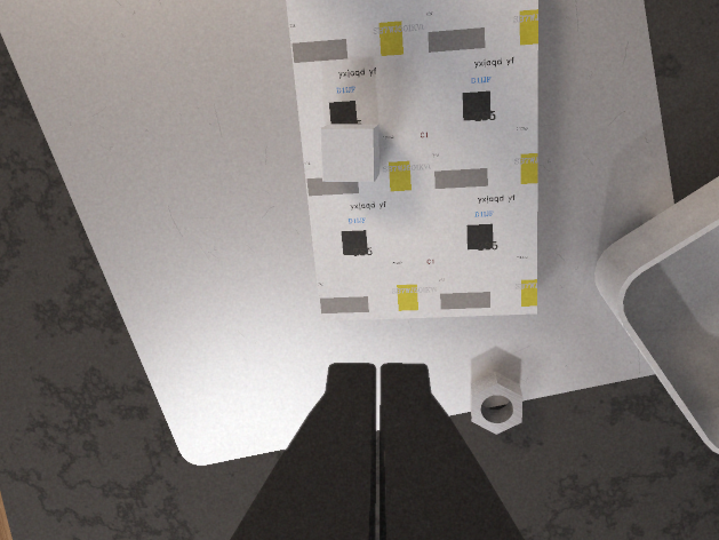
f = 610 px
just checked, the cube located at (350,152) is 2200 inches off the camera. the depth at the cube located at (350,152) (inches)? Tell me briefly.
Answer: I think there's been a mix-up: it looks like 15.1 inches, not 2200 inches.
